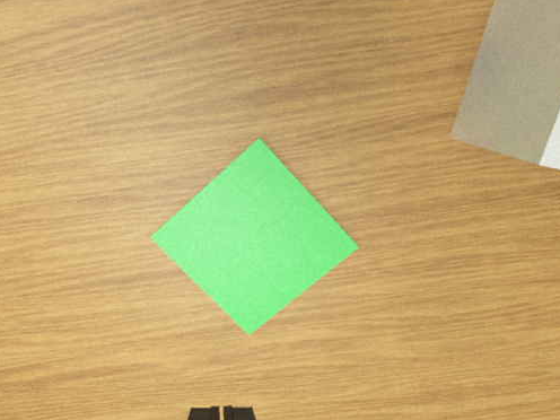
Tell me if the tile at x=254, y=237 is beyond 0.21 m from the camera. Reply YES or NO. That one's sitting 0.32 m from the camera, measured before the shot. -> YES
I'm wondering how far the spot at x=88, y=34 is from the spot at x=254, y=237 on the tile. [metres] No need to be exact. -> 0.17 m
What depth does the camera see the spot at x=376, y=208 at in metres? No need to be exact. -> 0.32 m
